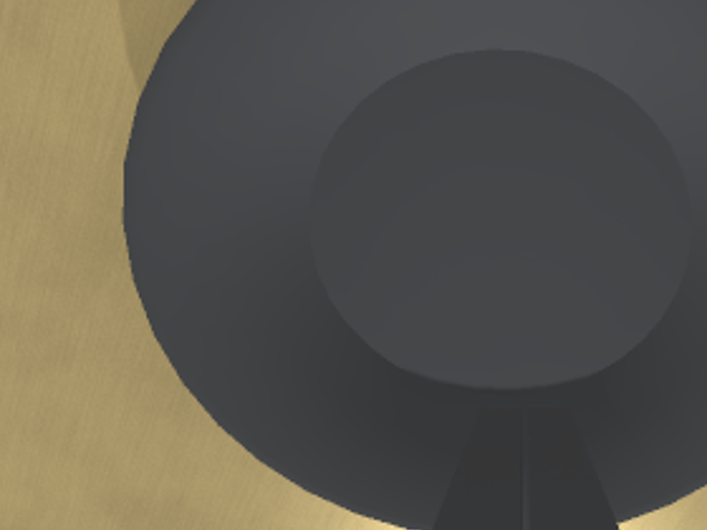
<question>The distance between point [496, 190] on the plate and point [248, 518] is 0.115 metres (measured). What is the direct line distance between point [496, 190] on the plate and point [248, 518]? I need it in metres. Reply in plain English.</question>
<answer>Between point [496, 190] on the plate and point [248, 518], the distance is 0.115 metres.</answer>
